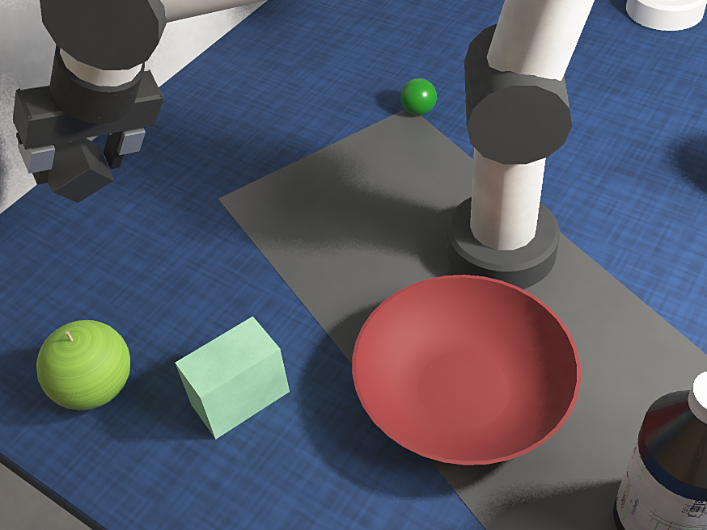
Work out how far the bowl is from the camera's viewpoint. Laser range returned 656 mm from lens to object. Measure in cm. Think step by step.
Distance = 65.6 cm (as stated)
No estimate is needed, so the answer is 65.6 cm.
